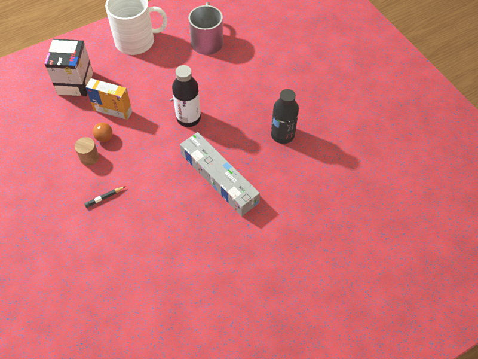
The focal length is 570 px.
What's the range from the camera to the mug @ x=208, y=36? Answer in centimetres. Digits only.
124.9
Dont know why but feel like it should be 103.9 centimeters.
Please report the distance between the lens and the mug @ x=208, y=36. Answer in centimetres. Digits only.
124.9
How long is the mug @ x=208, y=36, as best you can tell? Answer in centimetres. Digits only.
10.7
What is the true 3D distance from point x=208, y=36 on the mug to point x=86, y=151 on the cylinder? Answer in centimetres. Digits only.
37.3
